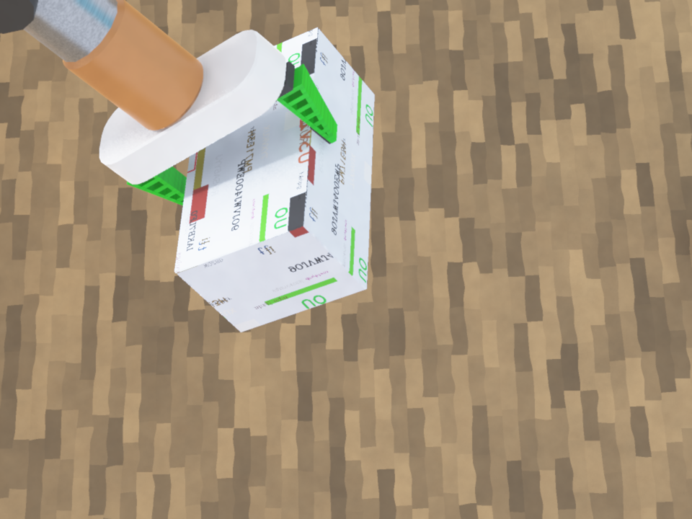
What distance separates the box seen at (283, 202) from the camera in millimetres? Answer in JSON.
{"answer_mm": 962}
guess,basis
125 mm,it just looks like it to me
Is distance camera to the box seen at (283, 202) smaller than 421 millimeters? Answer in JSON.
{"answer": false}
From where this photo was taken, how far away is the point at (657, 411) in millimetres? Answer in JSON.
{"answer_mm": 2182}
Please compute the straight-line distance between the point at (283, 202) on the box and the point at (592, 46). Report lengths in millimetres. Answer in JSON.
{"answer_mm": 1545}
